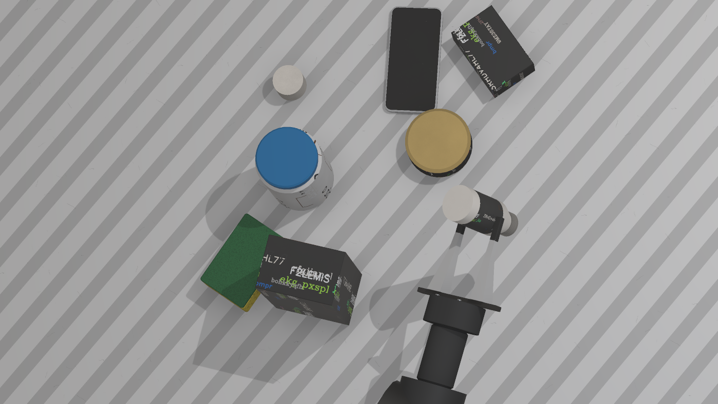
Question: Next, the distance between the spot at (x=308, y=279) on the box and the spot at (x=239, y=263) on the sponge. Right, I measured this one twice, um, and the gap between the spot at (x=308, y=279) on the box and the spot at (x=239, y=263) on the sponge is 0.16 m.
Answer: 0.16 m

